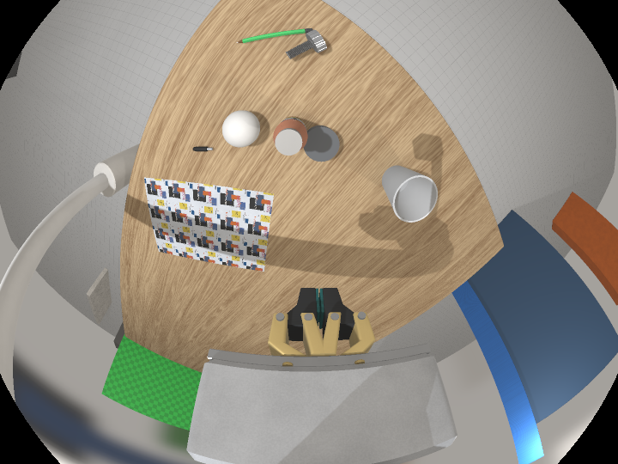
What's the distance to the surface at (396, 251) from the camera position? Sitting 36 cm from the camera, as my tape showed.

It's 36 cm away.

